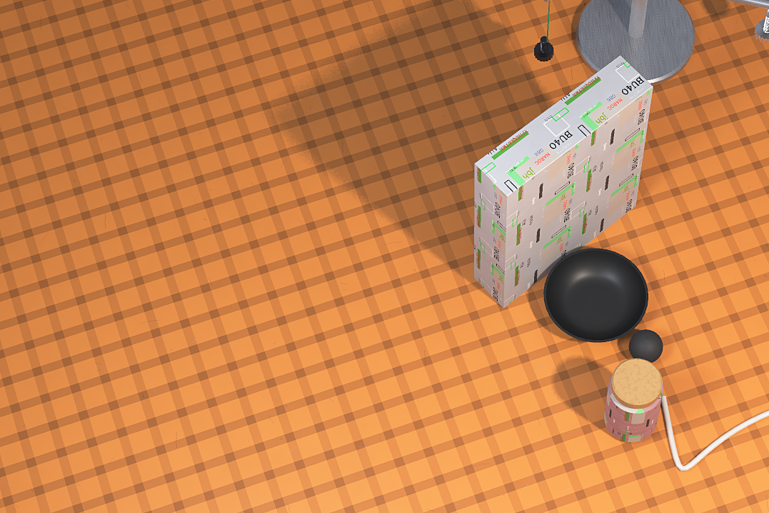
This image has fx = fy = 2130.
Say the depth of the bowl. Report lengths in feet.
8.3
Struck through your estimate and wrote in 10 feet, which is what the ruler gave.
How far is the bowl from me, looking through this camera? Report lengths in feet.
10
